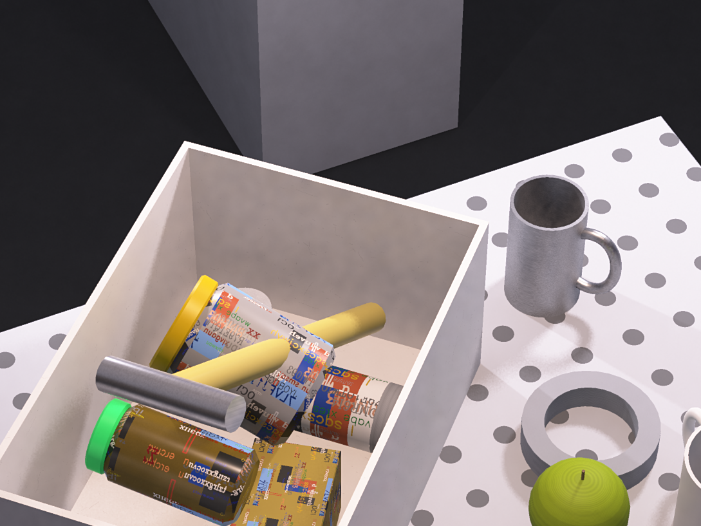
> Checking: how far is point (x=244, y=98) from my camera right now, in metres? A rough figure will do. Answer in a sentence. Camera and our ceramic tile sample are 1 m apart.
Point (x=244, y=98) has a depth from the camera of 3.3 m.
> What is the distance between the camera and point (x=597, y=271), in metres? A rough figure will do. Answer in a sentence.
Point (x=597, y=271) has a depth from the camera of 2.1 m.
